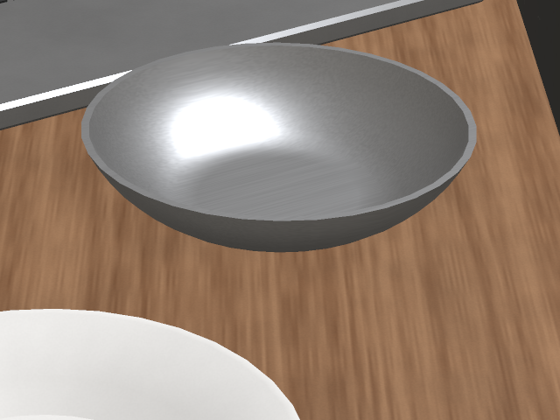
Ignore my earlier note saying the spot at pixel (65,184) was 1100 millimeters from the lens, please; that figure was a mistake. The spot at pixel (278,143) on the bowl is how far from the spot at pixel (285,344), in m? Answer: ~0.143 m
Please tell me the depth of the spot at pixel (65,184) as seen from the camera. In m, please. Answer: ~0.807 m
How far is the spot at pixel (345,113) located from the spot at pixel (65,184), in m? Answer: ~0.118 m
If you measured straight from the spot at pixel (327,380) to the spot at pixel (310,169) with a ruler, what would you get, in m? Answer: ~0.145 m
